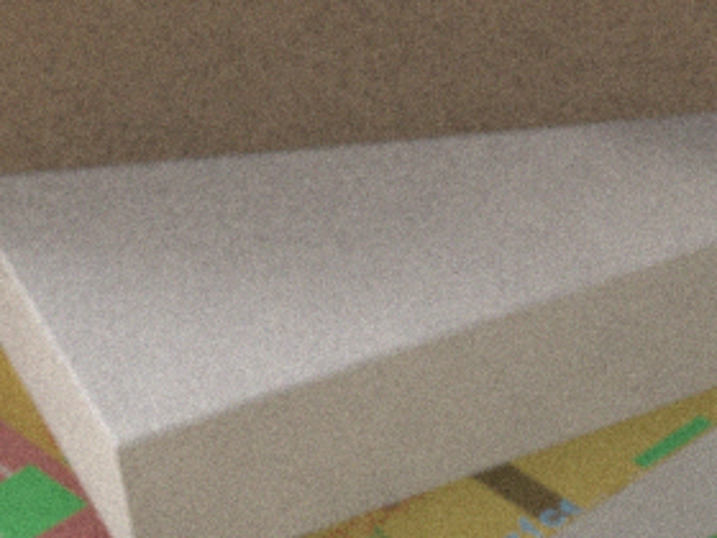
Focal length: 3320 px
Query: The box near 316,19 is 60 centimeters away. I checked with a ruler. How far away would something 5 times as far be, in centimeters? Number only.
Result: 300
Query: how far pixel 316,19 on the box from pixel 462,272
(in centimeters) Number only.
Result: 5.6
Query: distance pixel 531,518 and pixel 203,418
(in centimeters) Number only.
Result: 6.2
